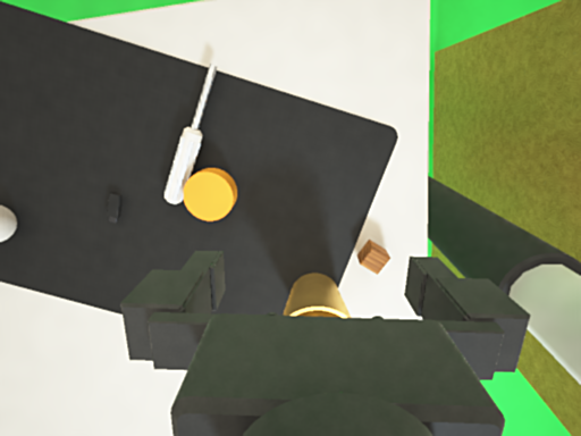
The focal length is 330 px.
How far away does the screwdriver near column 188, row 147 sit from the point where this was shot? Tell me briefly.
Estimated at 11.7 inches.

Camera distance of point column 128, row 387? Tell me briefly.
About 16.5 inches.

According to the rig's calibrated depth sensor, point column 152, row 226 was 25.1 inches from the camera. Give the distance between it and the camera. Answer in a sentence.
It's 25.1 inches away.

